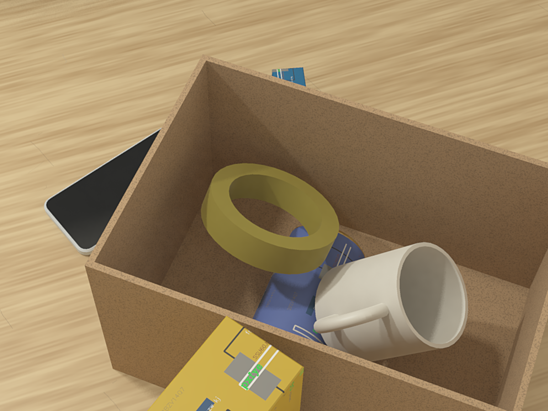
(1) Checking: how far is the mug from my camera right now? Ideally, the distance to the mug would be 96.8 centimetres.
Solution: approx. 75.9 centimetres
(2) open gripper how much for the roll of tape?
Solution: approx. 10.2 centimetres
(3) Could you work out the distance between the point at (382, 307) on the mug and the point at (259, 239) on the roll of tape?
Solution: approx. 10.1 centimetres
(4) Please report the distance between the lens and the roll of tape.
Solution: approx. 77.7 centimetres
